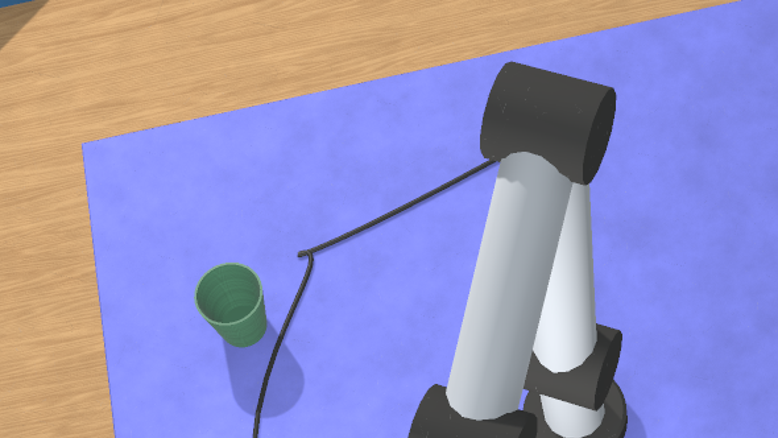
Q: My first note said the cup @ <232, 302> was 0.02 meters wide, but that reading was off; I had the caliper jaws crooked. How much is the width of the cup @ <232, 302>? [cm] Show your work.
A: Depth ≈ 266.5 cm
Edge pixels: (207, 271), (264, 333)
Size in the image = √((264 - 207)² + (333 - 271)²) = 84 px
Focal length ≈ 2170 px
Real size = depth × size in the image / focal length = 266.5 × 84 / 2170 = 10.3 cm
